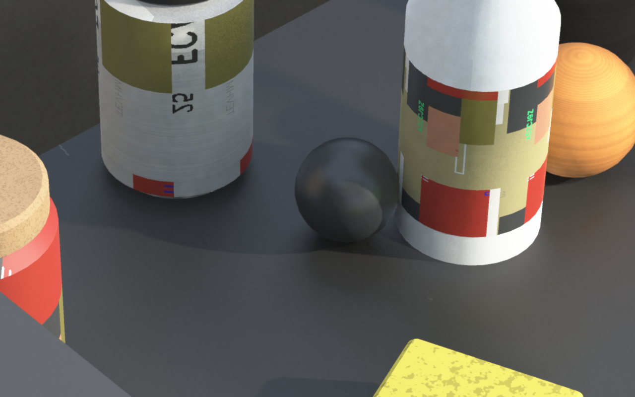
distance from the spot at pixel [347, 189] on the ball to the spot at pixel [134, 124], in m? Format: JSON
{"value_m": 0.093}
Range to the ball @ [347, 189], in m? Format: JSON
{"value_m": 1.024}
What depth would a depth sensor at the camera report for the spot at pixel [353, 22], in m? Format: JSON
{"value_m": 1.171}
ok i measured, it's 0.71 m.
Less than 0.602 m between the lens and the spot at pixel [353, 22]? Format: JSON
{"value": false}
